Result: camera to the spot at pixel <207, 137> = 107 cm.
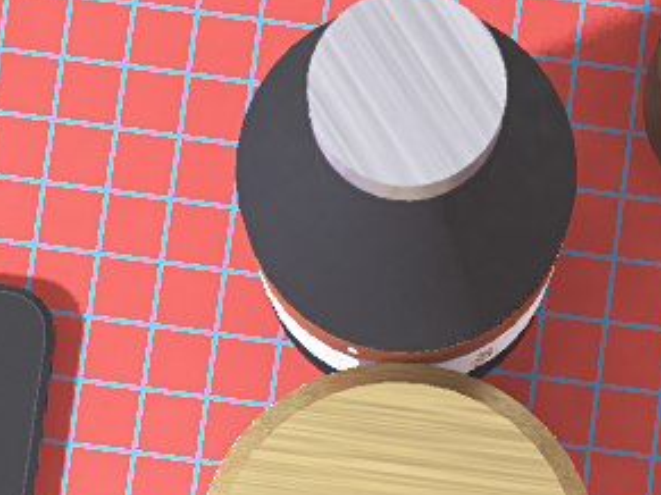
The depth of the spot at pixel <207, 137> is 107 cm.
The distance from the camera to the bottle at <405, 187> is 75.4 cm.
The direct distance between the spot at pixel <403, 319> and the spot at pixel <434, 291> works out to 1.5 cm.
